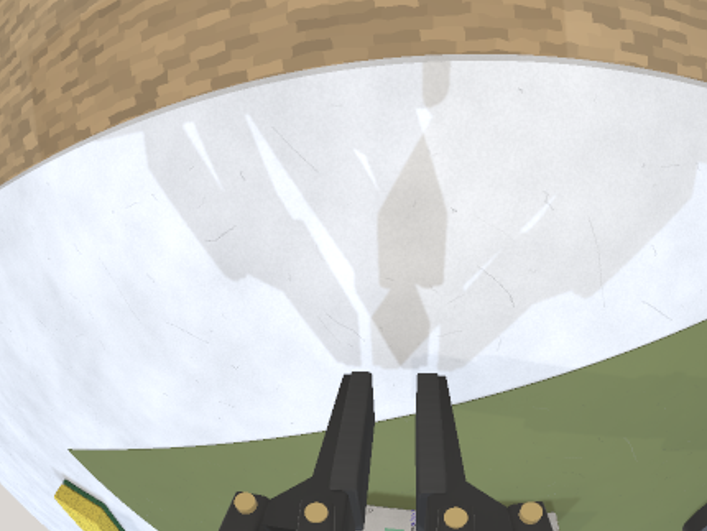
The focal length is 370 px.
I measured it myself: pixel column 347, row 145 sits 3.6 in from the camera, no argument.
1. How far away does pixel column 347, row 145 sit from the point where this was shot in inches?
3.6 in
